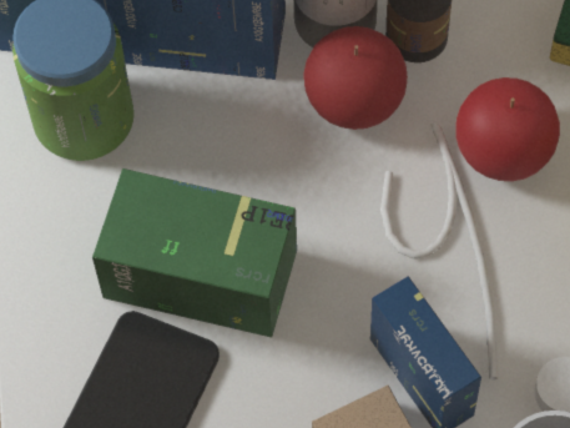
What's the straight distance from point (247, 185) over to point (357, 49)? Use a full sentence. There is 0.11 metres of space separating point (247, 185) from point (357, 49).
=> Between point (247, 185) and point (357, 49), the distance is 0.11 metres.
